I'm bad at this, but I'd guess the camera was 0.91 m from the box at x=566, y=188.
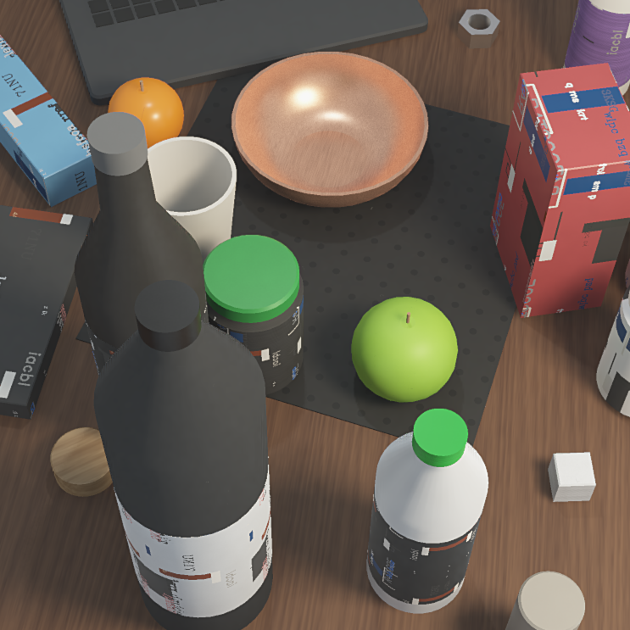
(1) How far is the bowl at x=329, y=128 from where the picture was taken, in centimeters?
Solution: 106.6 cm or so.
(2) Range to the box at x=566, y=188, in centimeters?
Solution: 84 cm or so.
